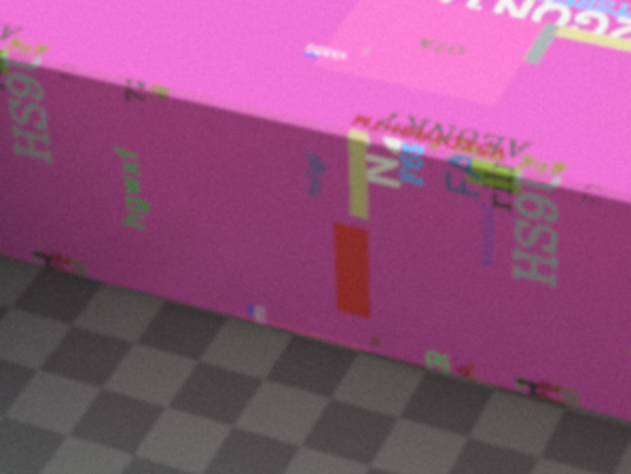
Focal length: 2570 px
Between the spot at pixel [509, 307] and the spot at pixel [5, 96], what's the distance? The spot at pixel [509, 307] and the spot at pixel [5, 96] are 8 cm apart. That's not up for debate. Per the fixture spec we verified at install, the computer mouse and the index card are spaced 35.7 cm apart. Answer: I get 8 cm.
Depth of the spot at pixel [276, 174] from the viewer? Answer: Depth: 36.3 cm.
